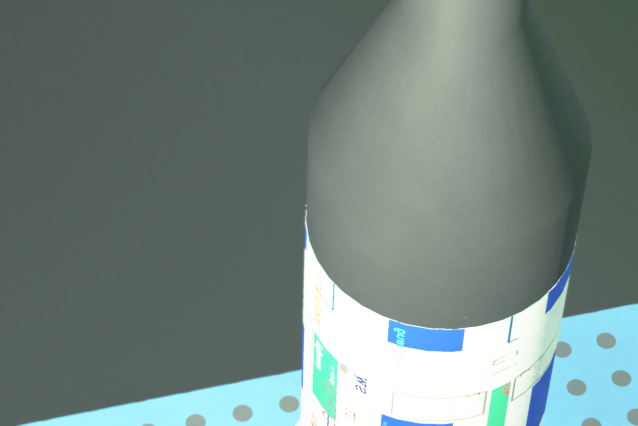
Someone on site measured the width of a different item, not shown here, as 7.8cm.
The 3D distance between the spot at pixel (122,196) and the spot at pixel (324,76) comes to 24cm.
